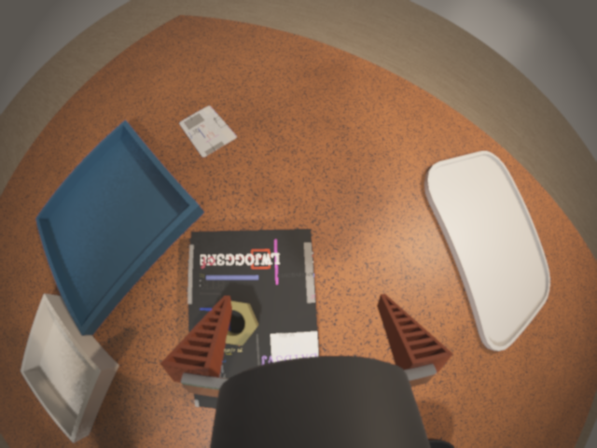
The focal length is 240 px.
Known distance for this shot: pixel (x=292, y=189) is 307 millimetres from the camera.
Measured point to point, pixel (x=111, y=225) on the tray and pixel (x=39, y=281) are 199 millimetres apart.
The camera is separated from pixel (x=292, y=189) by 307 millimetres.
